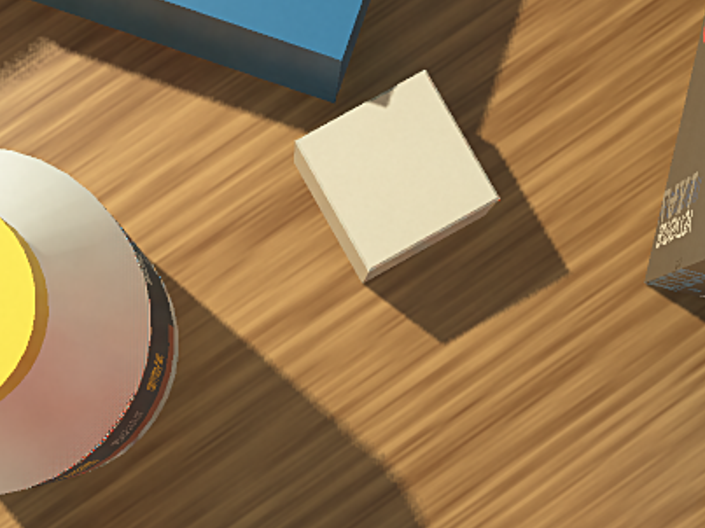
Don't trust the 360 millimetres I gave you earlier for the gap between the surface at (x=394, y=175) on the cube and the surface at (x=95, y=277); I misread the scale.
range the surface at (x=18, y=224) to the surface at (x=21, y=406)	25 millimetres
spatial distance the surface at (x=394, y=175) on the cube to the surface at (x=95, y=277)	86 millimetres
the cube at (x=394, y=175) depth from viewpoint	325 millimetres
